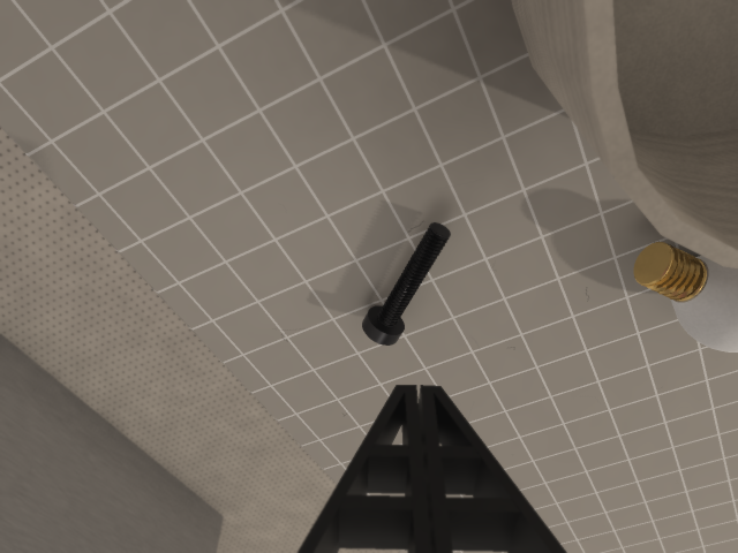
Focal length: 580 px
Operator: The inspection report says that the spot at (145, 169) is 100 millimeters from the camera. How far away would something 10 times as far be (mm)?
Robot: 1000 millimeters.
